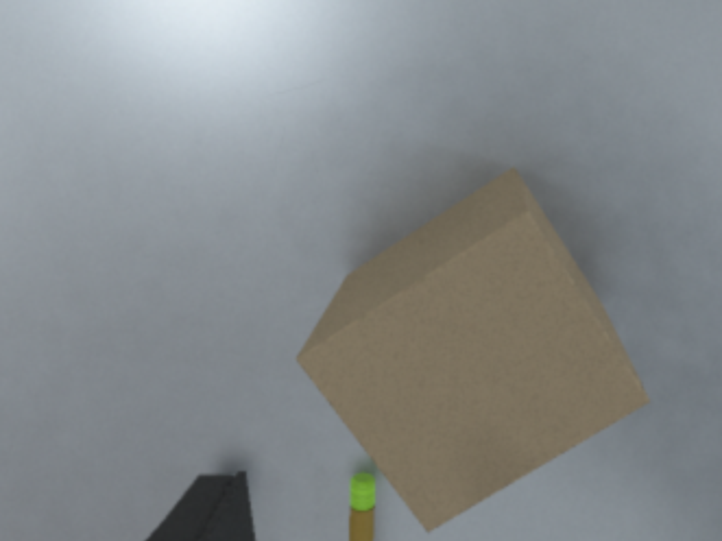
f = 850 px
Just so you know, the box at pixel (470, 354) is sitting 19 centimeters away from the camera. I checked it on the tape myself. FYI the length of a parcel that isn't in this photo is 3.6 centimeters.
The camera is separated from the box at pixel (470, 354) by 19 centimeters.
